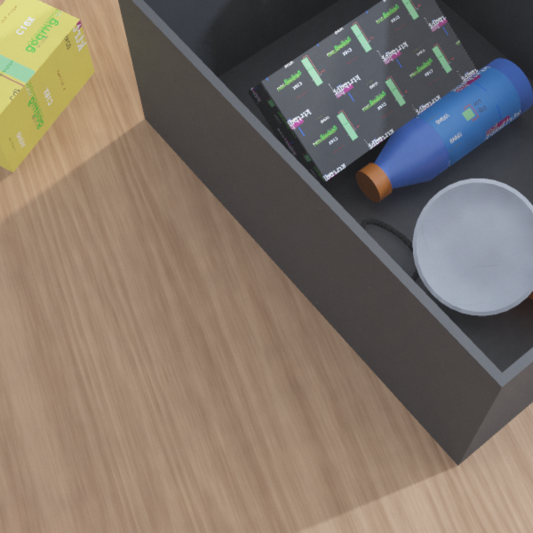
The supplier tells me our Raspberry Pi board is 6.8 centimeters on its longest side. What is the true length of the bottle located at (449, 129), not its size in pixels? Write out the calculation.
Depth ≈ 81.3 cm
Endpoints: (363, 191), (524, 74)
Size in pixels = √((524 - 363)² + (191 - 74)²) = 199 px
Focal length ≈ 980 px
Physical size = depth · size in pixels / focal length = 81.3 · 199 / 980 = 16.5 cm
